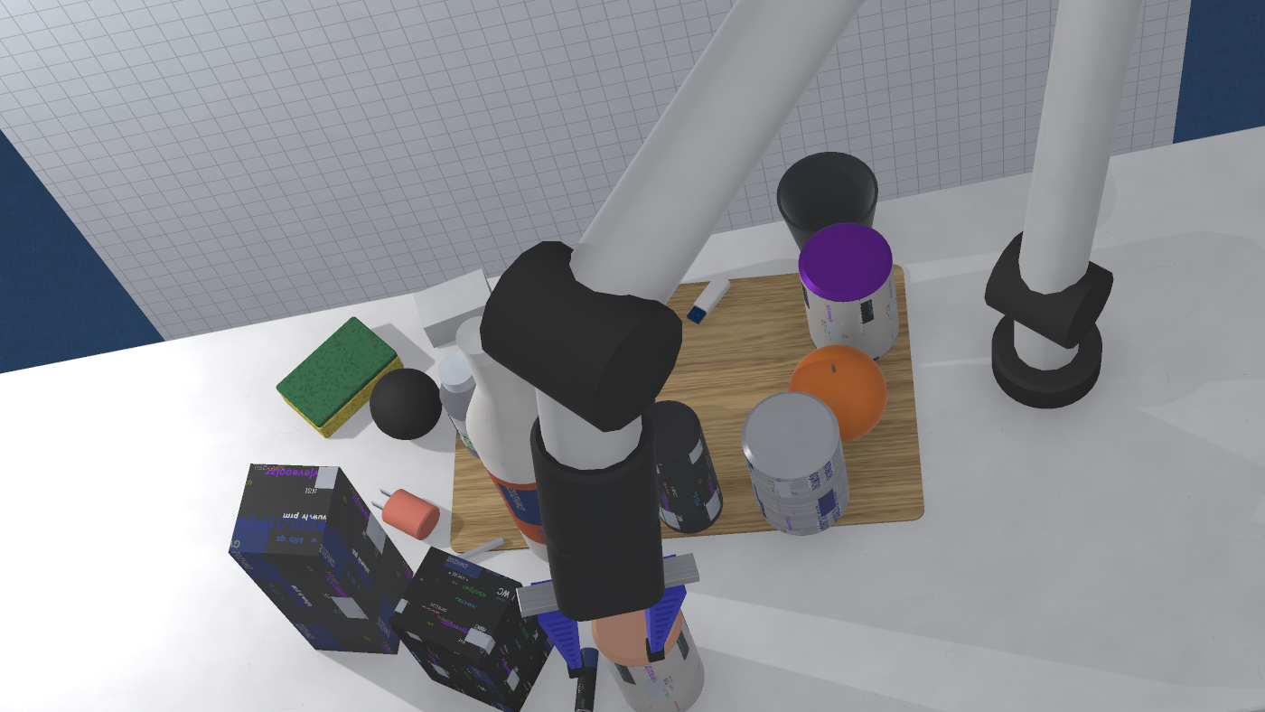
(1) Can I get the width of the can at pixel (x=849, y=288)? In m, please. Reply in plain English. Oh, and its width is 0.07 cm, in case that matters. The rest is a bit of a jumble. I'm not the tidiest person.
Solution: Roughly 0.07m. The 0.07 cm figure must have the wrong number or unit.
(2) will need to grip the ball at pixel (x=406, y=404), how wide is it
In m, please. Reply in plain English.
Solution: It measures about 0.06m.
